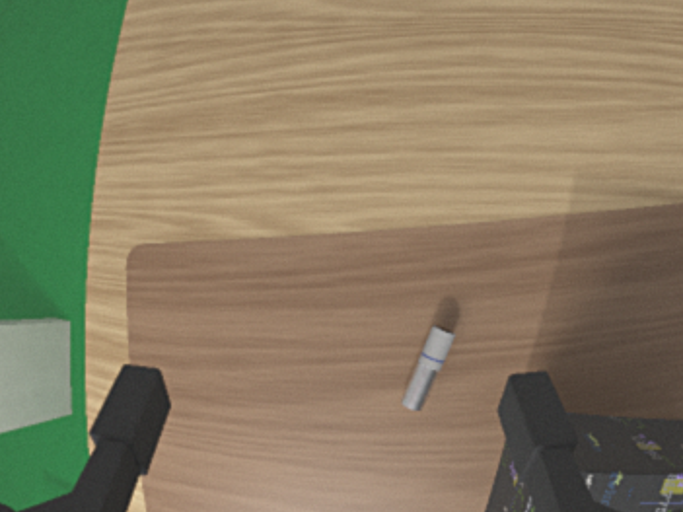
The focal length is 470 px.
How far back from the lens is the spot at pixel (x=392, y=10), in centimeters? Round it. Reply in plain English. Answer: The camera depth at the spot at pixel (x=392, y=10) is 29 cm.
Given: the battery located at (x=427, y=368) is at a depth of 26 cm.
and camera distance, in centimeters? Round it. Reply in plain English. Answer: The depth of the battery located at (x=427, y=368) is 26 cm.
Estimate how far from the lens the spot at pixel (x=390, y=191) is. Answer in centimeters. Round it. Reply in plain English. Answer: Along the camera's viewing axis, the spot at pixel (x=390, y=191) is 28 cm out.
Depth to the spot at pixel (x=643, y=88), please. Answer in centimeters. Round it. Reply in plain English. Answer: Relative to the camera, the spot at pixel (x=643, y=88) sits at a depth of 25 cm.
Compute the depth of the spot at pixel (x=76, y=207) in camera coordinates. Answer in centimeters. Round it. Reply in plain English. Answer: The camera is separated from the spot at pixel (x=76, y=207) by 139 cm.
